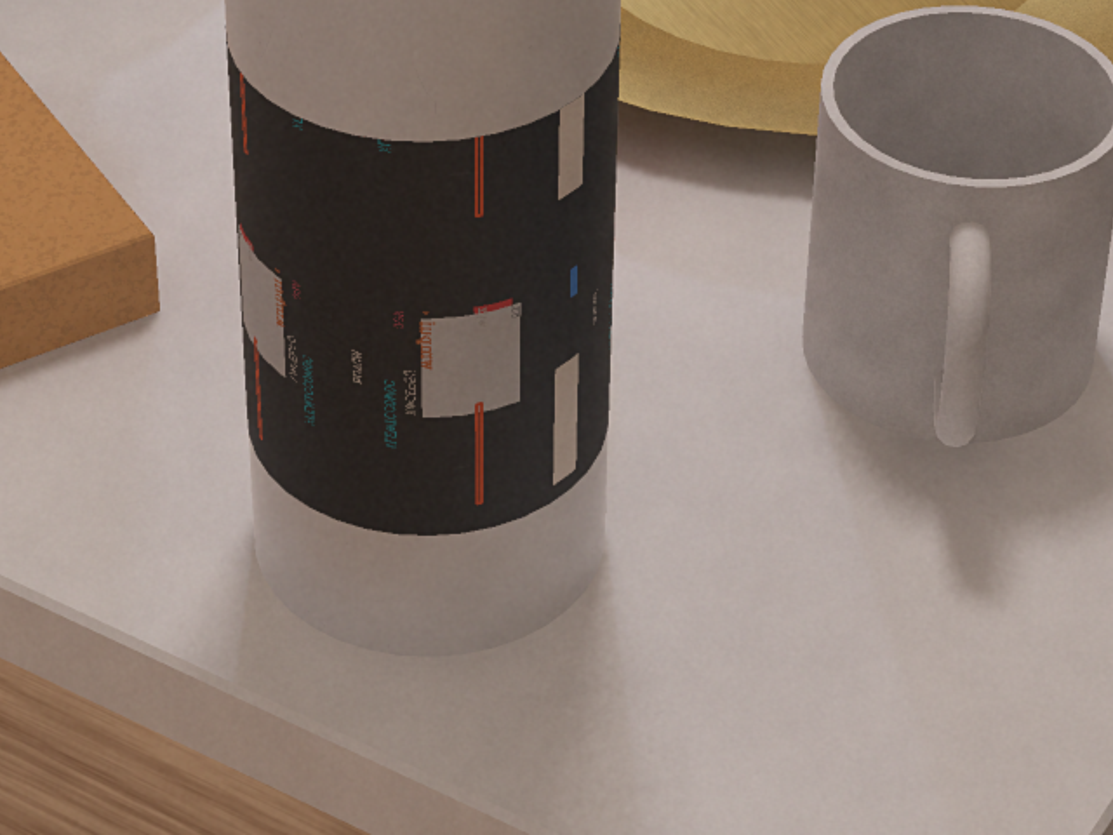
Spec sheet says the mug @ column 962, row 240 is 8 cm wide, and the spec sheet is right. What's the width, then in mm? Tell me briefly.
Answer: 80 mm
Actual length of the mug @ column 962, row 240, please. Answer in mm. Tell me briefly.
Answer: It's 120 mm long.
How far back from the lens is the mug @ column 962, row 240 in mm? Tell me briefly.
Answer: That's 916 mm.
